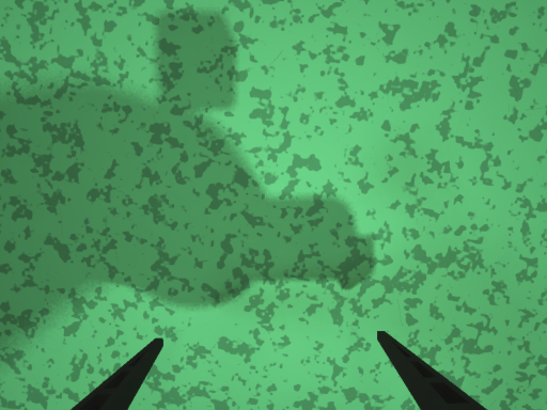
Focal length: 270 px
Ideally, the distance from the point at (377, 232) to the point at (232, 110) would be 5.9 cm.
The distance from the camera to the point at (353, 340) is 19 cm.
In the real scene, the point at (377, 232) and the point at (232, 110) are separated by 12.7 cm, point to point.
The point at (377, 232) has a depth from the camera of 18.6 cm.
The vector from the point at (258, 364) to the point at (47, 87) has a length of 23.5 cm.
